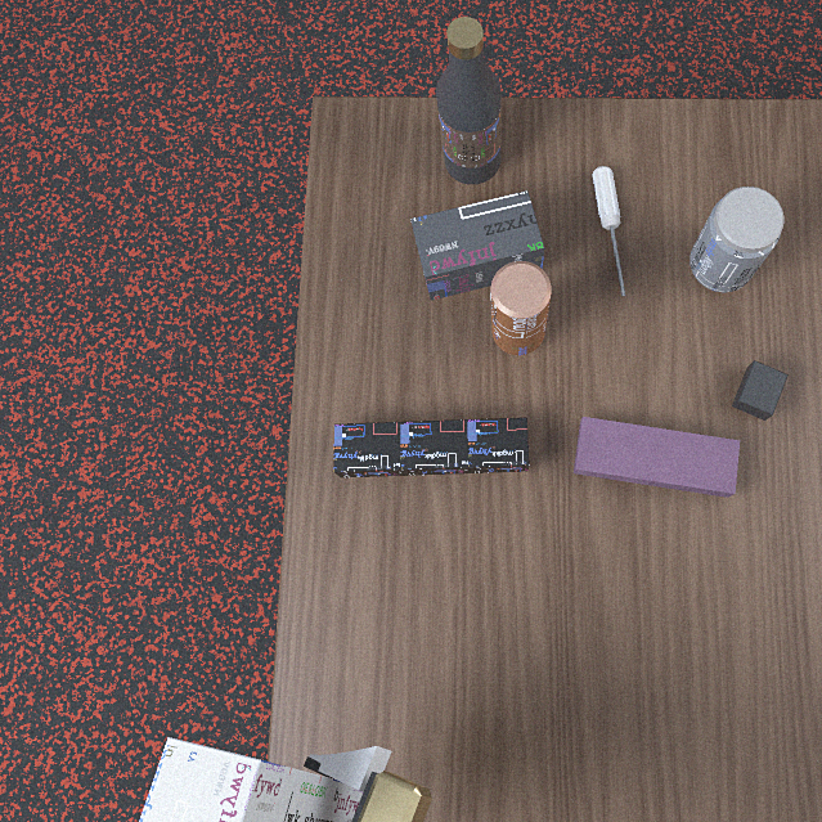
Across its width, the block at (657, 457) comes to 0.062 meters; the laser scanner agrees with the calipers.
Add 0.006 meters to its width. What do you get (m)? 0.068 meters
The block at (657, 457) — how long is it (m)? about 0.17 meters
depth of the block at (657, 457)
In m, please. about 1.036 meters
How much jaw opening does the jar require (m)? about 0.07 meters
